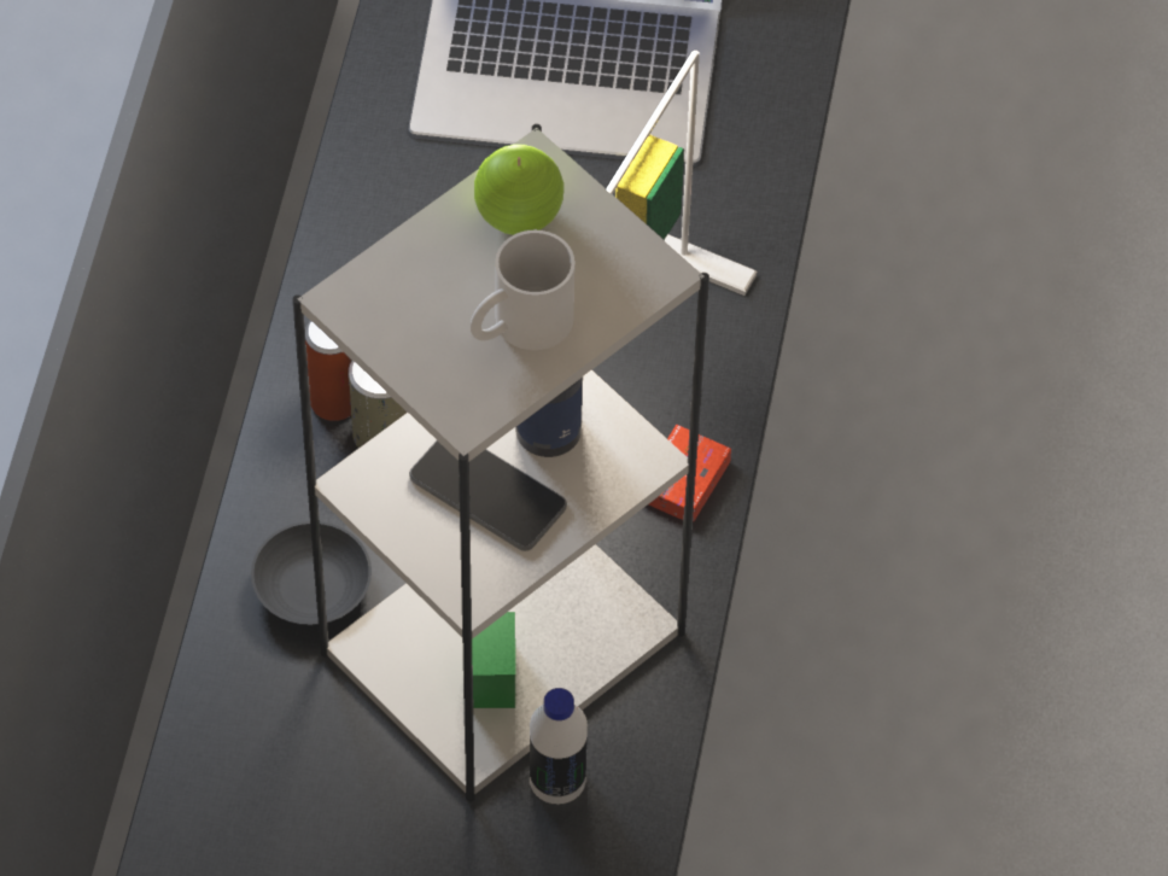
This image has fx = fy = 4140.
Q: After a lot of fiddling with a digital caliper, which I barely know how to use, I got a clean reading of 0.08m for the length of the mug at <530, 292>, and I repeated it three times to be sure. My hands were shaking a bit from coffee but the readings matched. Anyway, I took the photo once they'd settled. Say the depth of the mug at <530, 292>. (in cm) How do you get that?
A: Real size = 8.0 cm (given)
Edges: (517, 346), (539, 231)
Size in the image = √((539 - 517)² + (346 - 231)²) = 117 px
Distance = focal length · real size / size in the image = 4140 · 8.0 / 117 = 283.1 cm
